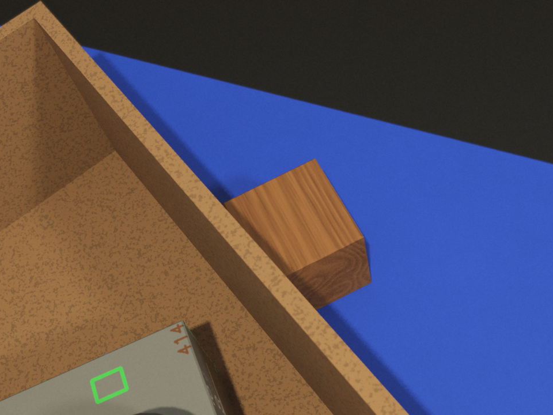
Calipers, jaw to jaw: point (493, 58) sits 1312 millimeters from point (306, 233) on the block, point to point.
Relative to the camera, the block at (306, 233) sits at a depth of 488 millimeters.
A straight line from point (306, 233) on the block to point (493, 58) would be 1312 millimeters long.
